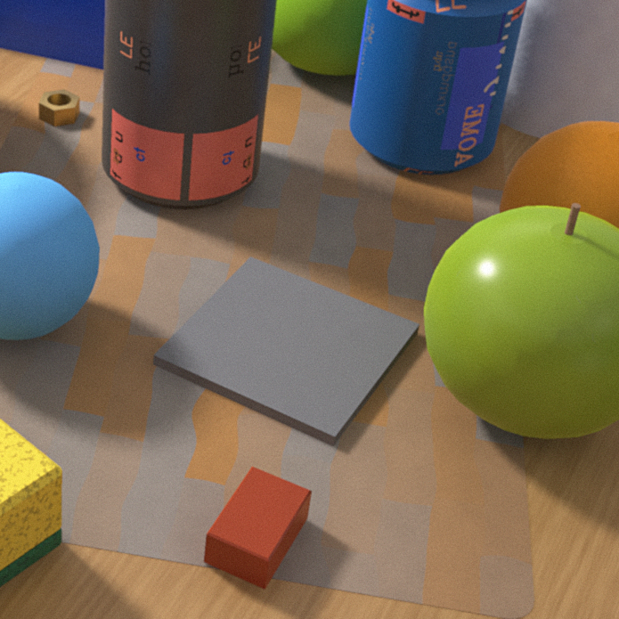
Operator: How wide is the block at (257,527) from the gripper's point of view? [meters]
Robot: 0.022m.
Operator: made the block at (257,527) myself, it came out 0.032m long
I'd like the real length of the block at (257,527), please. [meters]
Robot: 0.032m.
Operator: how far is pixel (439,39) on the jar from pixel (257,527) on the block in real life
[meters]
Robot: 0.219m.
